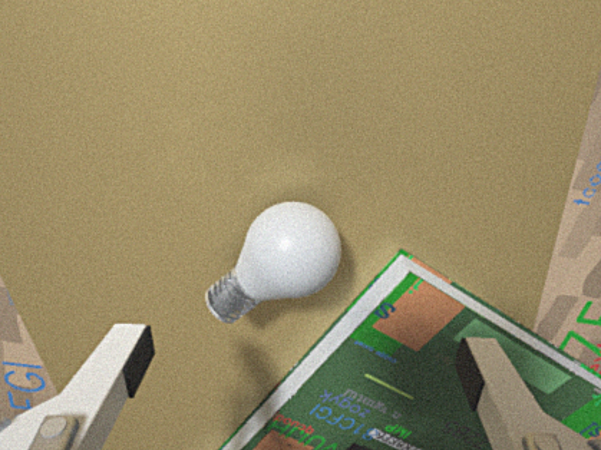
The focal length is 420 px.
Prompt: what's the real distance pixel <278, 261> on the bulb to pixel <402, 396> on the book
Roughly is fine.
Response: approx 10 centimetres

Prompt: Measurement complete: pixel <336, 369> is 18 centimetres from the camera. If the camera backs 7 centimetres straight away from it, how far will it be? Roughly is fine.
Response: Going by the figure you gave, it's 25 centimetres.

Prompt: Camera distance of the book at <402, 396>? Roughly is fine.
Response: Depth: 19 centimetres.

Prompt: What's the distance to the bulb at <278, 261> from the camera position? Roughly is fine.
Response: 14 centimetres from the camera.

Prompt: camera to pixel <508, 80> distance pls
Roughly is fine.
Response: 14 centimetres.

